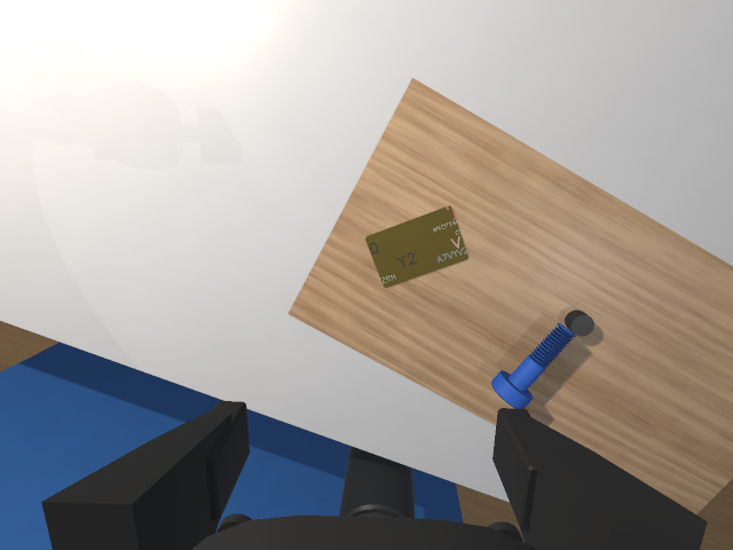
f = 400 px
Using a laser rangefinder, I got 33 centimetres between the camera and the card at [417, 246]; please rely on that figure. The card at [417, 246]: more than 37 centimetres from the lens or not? no
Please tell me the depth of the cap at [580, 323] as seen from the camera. 32 centimetres
